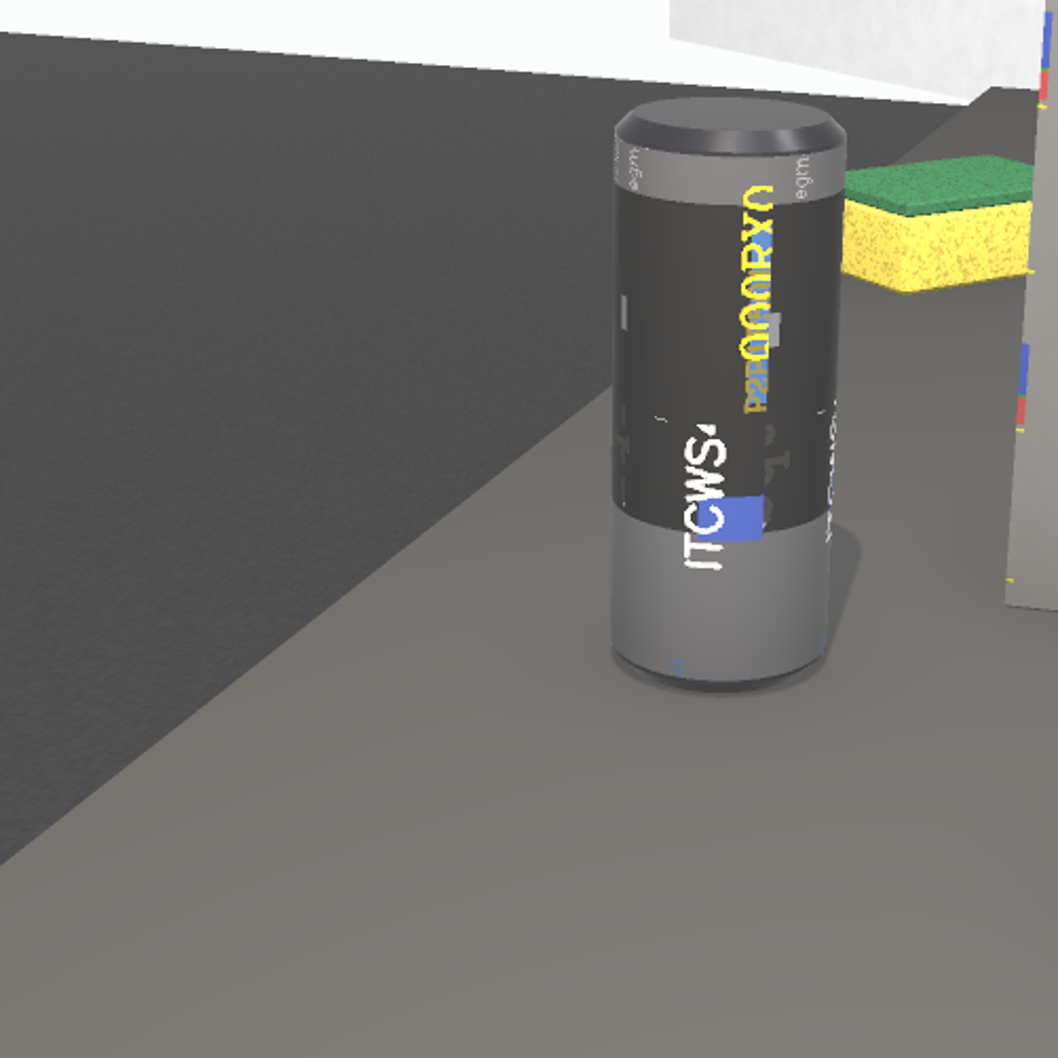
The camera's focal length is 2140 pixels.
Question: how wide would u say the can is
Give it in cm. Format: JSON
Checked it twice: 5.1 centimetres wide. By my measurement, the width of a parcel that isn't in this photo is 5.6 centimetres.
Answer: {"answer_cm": 5.1}

